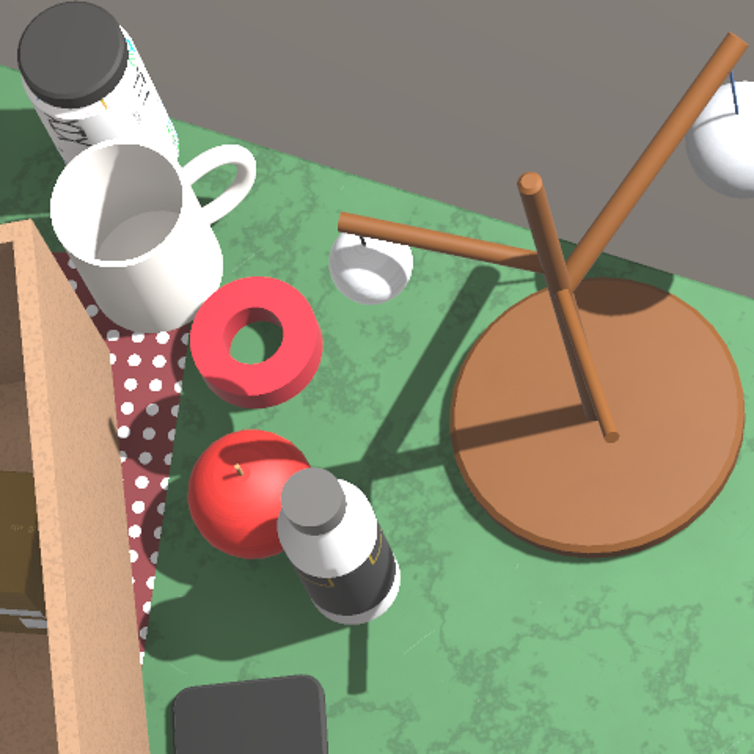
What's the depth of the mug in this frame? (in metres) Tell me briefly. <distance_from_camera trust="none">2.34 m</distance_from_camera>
The camera is 1.98 m from the mug.
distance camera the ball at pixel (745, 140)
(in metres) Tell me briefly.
1.76 m from the camera.
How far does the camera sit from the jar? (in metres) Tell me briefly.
Estimated at 1.87 m.
